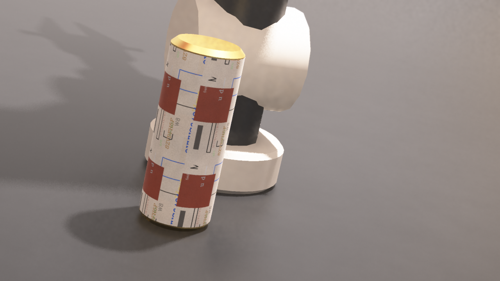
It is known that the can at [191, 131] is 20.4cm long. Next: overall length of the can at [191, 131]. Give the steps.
Physical size = 20.4 cm, as given
So the length is 20.4 cm.
